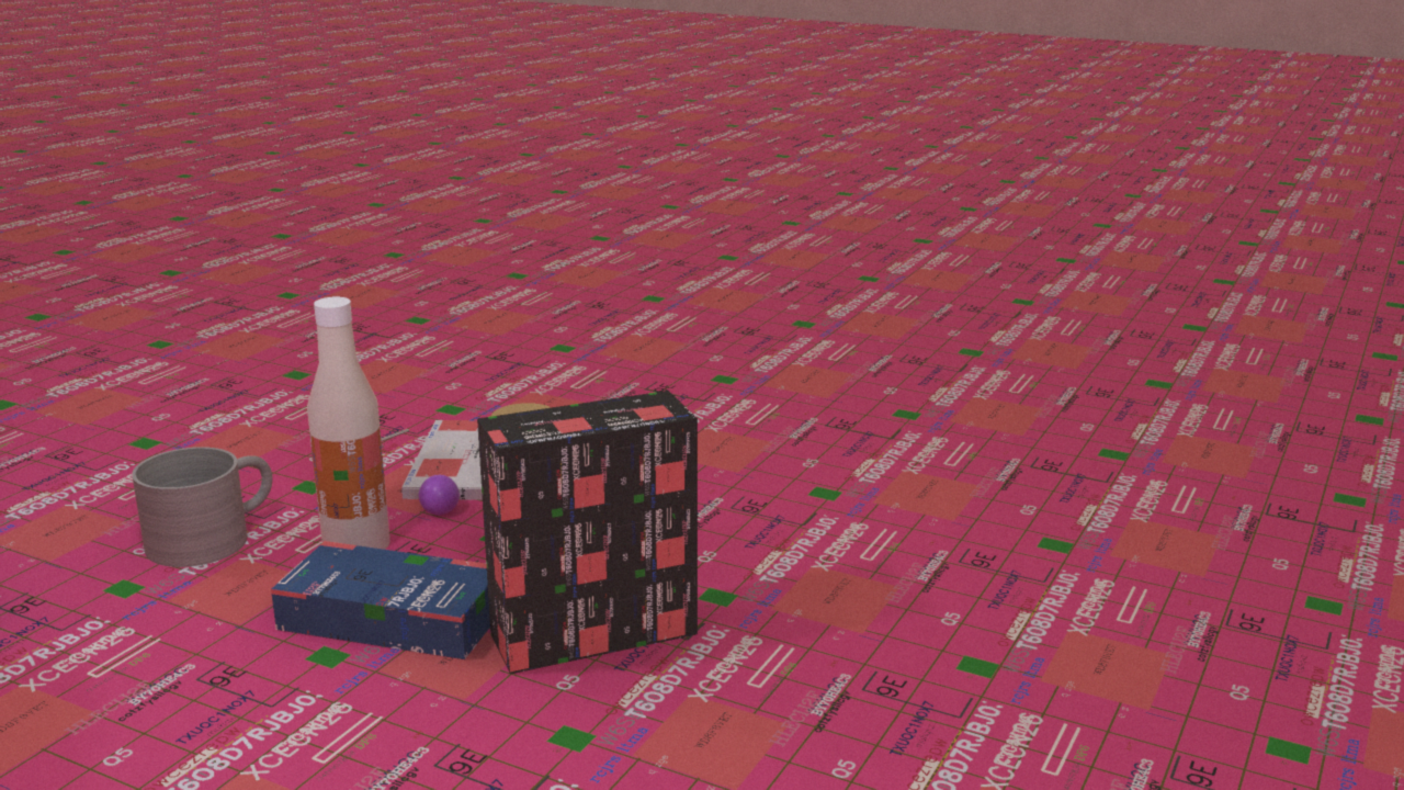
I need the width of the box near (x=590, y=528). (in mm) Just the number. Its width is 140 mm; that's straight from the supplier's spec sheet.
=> 140
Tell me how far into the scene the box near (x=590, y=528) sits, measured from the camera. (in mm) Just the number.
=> 921
